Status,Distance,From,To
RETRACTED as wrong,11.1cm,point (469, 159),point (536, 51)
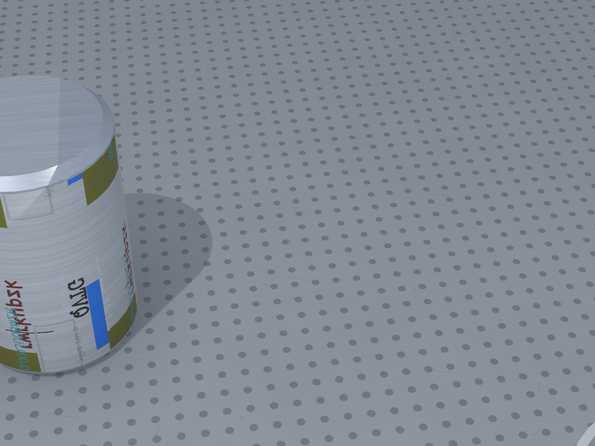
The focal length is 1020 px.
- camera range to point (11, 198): 37.1cm
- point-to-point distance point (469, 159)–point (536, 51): 12.4cm
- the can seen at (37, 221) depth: 38cm
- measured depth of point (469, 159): 55.9cm
